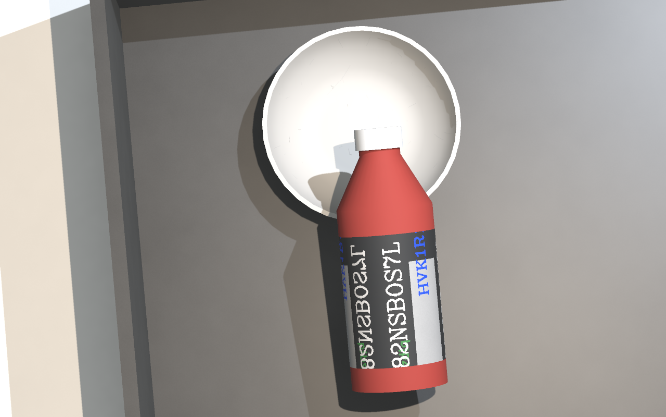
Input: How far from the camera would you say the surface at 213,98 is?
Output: Approx. 1.48 m.
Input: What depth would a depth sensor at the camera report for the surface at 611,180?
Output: Approx. 1.47 m.
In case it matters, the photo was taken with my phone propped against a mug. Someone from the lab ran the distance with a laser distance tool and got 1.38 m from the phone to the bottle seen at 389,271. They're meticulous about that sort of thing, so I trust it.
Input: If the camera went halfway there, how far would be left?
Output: 0.69 m.
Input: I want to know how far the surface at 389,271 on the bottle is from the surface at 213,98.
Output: Approx. 0.19 m.
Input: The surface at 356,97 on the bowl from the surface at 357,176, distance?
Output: Approx. 0.1 m.
